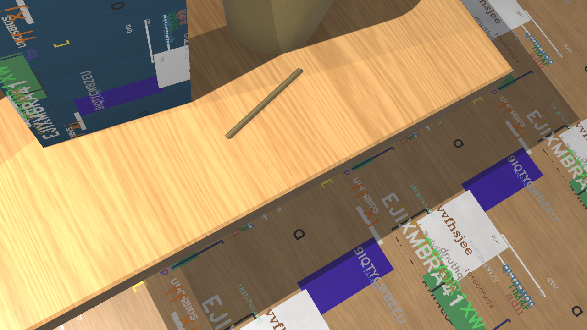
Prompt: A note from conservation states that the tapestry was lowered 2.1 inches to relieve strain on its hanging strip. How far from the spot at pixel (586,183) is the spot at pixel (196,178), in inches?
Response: Roughly 38.6 inches.

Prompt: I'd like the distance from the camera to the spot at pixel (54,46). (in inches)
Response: Roughly 9.7 inches.

